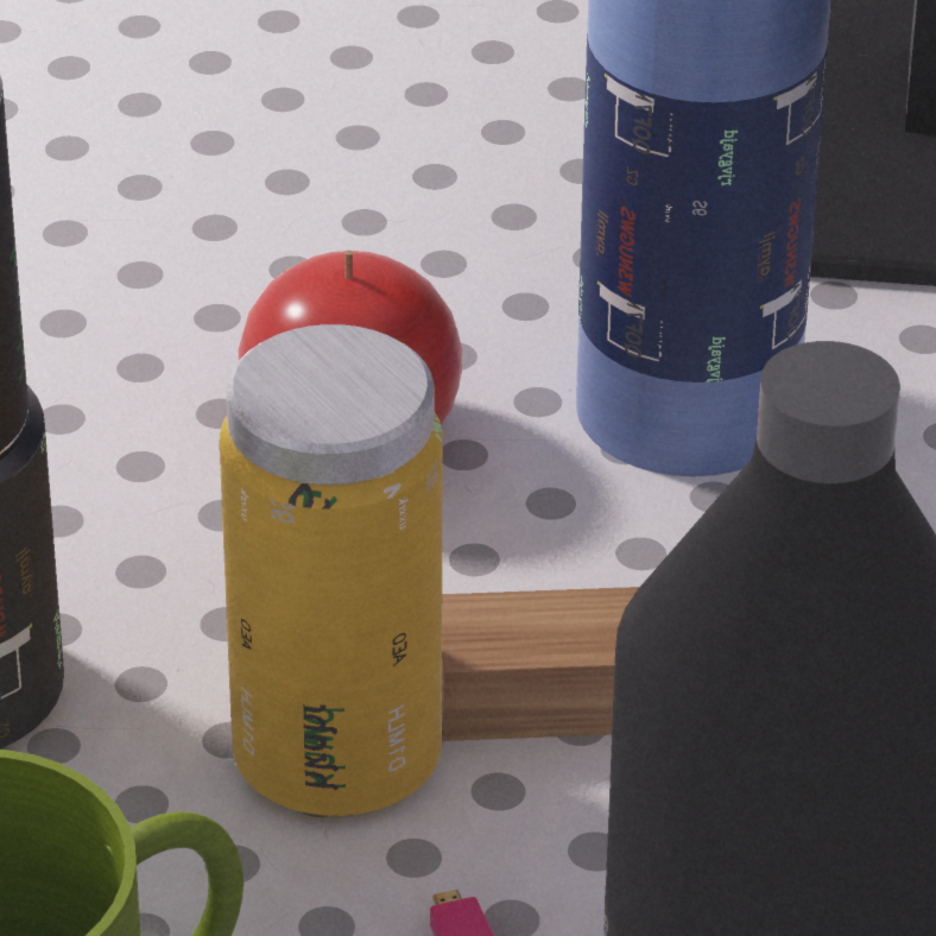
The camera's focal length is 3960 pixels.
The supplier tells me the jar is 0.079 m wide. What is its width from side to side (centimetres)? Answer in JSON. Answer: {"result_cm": 7.9}
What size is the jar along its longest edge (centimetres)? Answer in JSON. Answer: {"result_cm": 19.1}
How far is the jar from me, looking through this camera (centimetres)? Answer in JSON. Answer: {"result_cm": 141.8}
